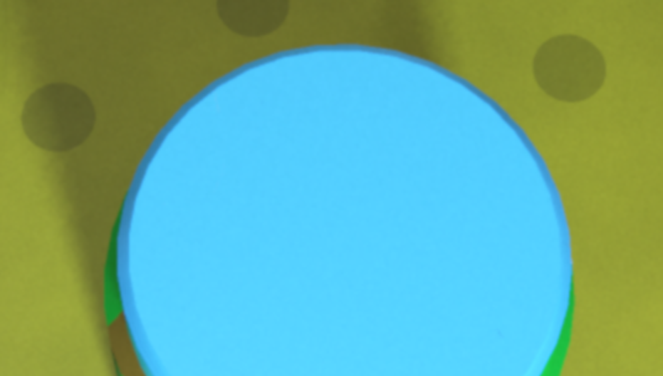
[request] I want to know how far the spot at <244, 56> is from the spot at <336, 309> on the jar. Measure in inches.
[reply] Straight-line distance, the spot at <336, 309> on the jar to the spot at <244, 56>: 5.6 in.
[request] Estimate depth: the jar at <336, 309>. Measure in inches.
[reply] The distance from the camera to the jar at <336, 309> is 13.5 in.
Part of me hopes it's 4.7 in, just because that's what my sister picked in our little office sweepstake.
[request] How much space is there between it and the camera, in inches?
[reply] The z-distance from the camera to the jar at <336, 309> is 13.5 in.
